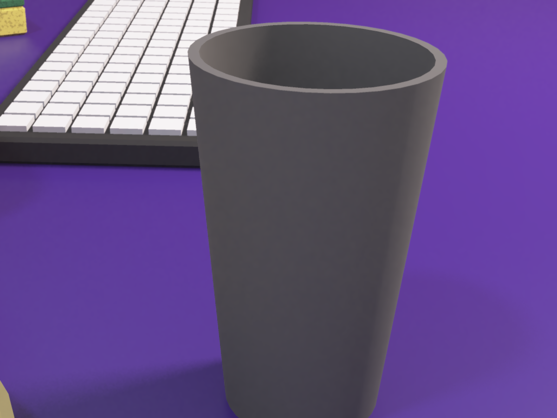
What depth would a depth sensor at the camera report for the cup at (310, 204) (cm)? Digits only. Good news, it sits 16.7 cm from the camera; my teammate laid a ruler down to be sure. 16.7
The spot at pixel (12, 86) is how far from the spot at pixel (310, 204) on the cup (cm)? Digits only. 28.1
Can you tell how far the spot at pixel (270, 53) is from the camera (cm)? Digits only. 19.9
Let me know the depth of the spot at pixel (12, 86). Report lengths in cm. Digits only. 41.3
